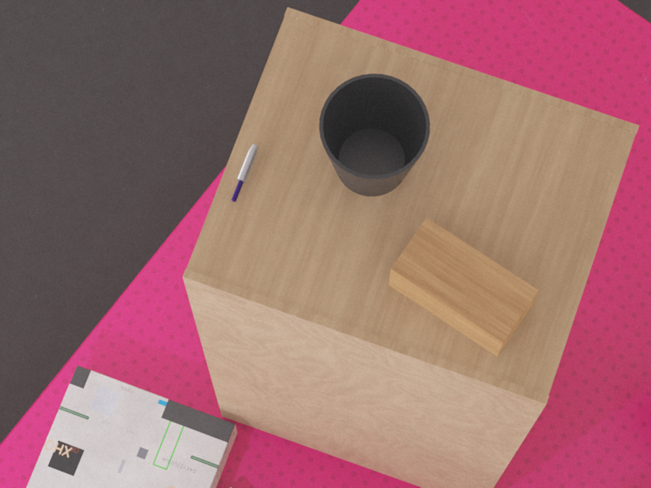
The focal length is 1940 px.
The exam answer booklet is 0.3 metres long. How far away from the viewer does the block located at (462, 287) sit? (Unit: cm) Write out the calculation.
Actual size: about 10.5 cm
Edges: (404, 248), (518, 323)
Size in pixels = sqrt((518 - 404)^2 + (323 - 248)^2) = 136 px
Depth = focal length * actual size / size in pixels = 1940 * 10.5 / 136 = 149.8 cm
